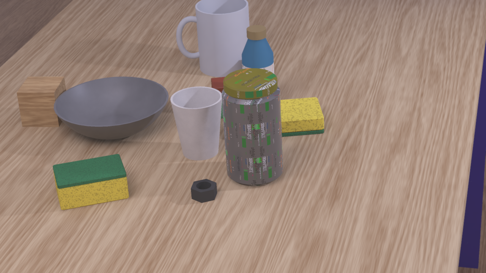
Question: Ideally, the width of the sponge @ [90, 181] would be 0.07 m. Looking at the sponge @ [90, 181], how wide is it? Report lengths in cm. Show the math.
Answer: Depth: about 142.6 cm
Opposite edges: (56, 187), (126, 175)
Apparent span = sqrt((126 - 56)^2 + (187 - 175)^2) = 71 px
Focal length: about 1050 px
Physical span = depth * apparent span / focal length = 142.6 * 71 / 1050 = 9.6 cm
